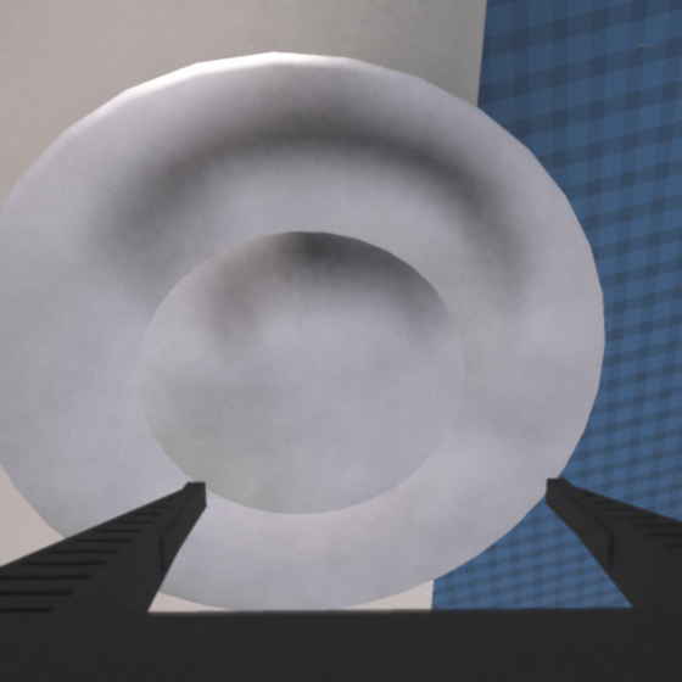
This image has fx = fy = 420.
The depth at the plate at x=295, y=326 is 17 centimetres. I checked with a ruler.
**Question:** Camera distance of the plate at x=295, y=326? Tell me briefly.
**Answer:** 17 centimetres, going by the figure you gave.

